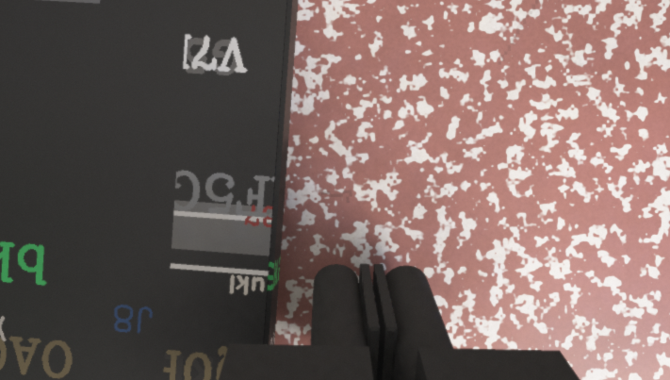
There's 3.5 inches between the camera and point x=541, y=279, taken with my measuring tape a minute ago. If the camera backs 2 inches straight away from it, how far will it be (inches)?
5.5

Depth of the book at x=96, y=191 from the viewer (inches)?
3.1

